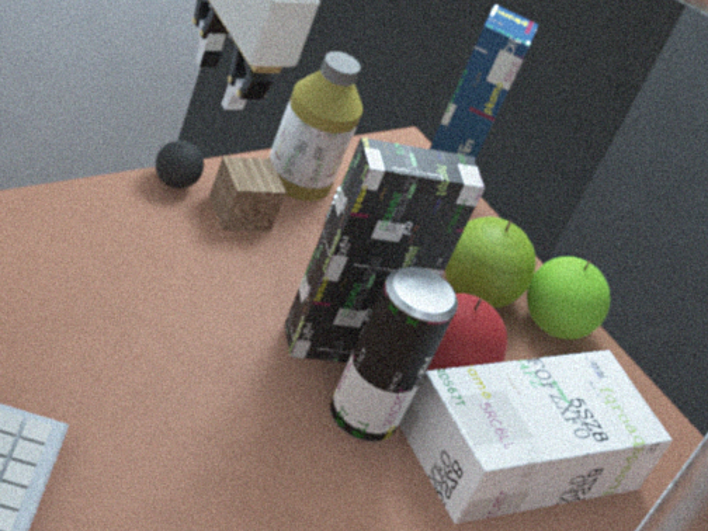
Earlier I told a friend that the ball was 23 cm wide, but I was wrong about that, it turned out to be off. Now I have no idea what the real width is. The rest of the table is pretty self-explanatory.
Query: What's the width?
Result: ~3.7 cm.
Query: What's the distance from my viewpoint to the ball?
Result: ~115.9 cm.
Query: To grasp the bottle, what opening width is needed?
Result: ~5.7 cm.
